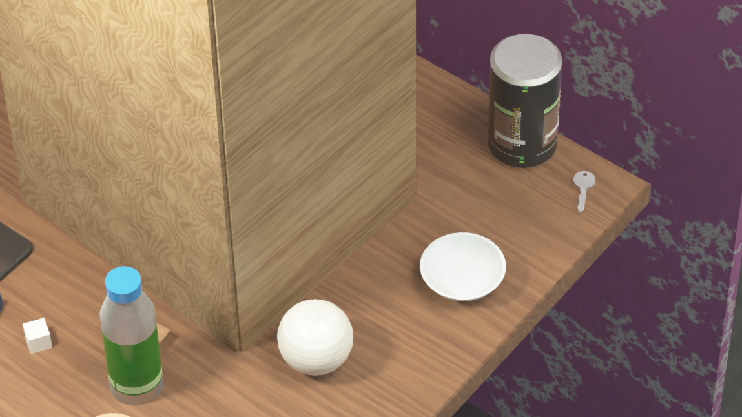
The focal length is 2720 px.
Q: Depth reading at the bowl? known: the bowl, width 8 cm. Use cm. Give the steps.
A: True span = 8.0 cm (from the question)
Endpoints: (420, 266), (505, 266)
Apparent span = 505 - 420 = 85 px
Depth = focal length · true span / apparent span = 2720 · 8.0 / 85 = 256.0 cm
